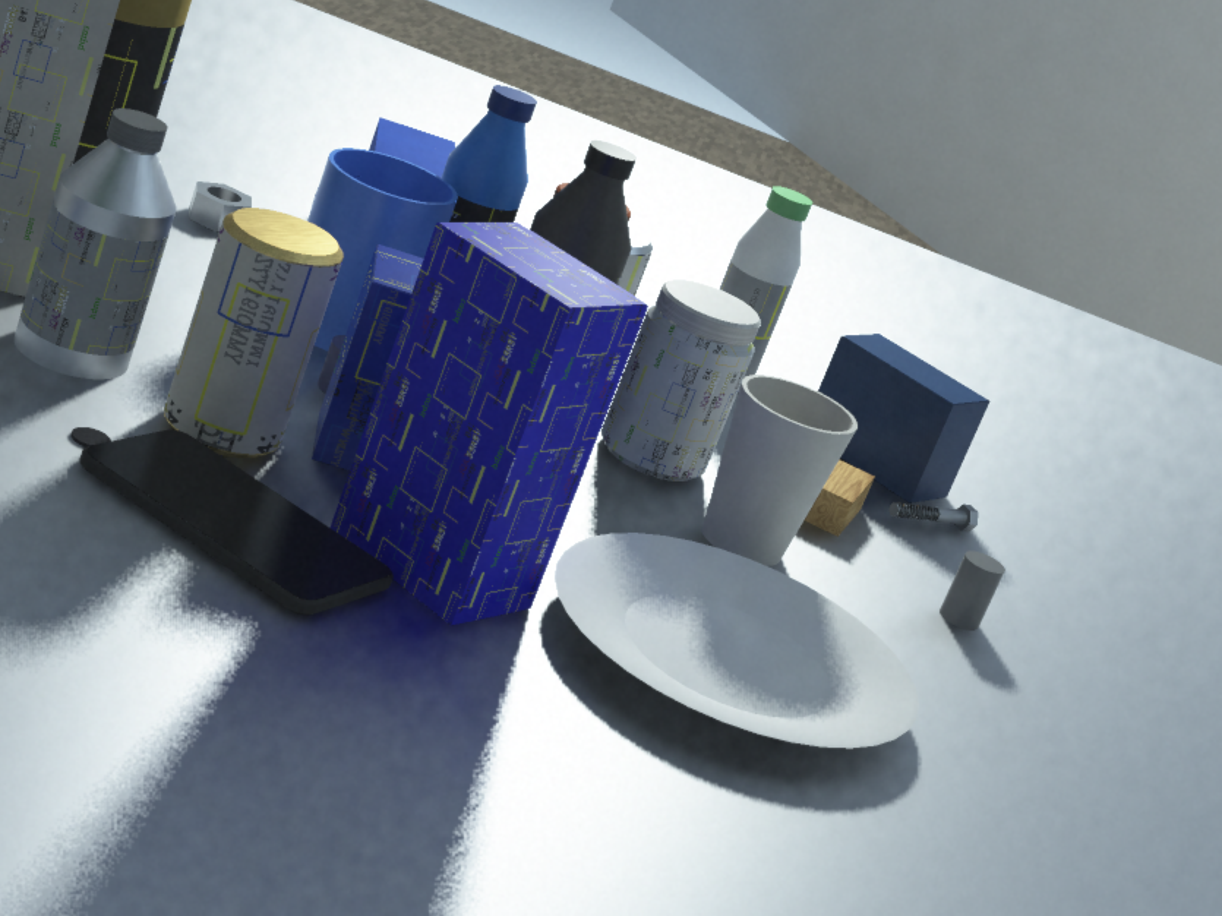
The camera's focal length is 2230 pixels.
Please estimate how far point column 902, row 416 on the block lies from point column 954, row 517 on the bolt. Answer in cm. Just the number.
7.7
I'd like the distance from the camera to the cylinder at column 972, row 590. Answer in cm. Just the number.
132.9
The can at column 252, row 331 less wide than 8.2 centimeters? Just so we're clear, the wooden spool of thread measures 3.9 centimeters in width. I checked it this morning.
Yes.
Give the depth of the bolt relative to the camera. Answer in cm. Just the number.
148
